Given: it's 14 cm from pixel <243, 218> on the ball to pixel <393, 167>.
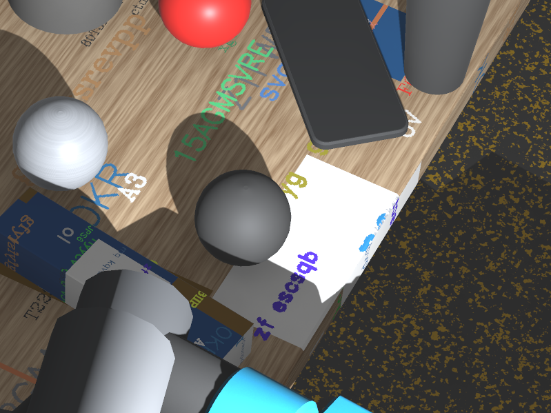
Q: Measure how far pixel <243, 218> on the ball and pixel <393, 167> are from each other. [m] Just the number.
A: 0.14
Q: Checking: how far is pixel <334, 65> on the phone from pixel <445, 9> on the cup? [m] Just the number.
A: 0.1
